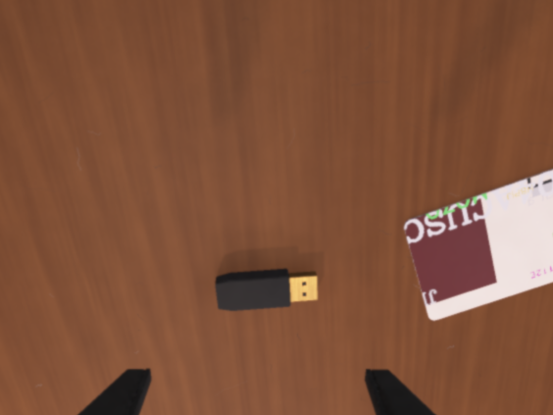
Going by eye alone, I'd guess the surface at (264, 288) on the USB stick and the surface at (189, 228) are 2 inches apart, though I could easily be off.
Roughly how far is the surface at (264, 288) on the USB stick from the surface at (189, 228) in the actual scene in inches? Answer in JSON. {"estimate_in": 1.6}
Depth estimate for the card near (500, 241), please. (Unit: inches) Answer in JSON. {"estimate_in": 7}
